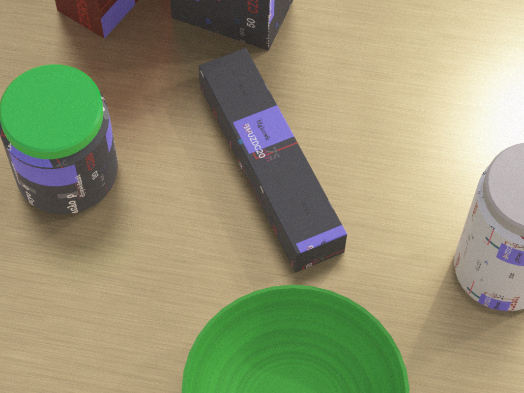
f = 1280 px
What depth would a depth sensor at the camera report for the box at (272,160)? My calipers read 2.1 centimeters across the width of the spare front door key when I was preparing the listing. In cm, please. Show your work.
Actual size ~ 5.2 cm
Endpoints: (244, 172), (298, 145)
Apparent size = sqrt((298 - 244)**2 + (172 - 145)**2) = 60 px
Depth = focal length * actual size / apparent size = 1280 * 5.2 / 60 = 110.9 cm
